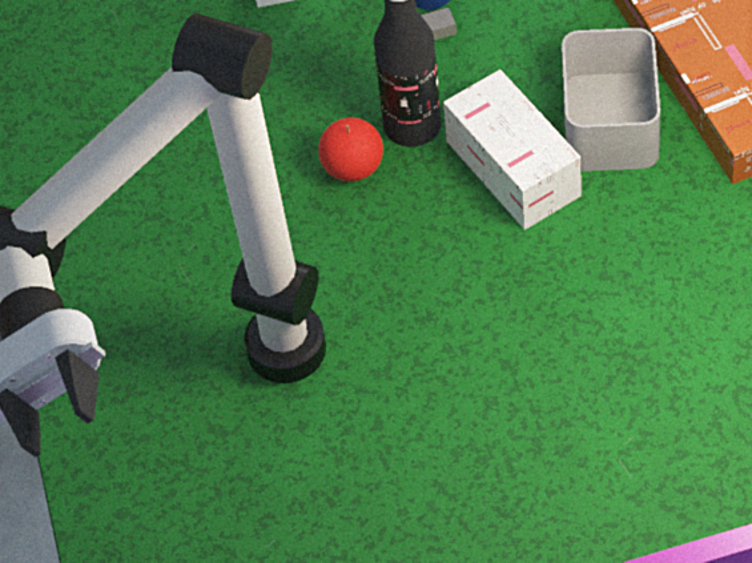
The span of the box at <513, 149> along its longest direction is 0.15 m.
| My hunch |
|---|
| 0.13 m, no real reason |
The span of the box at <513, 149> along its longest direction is 0.15 m.
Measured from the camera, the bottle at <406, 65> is 2.48 m away.
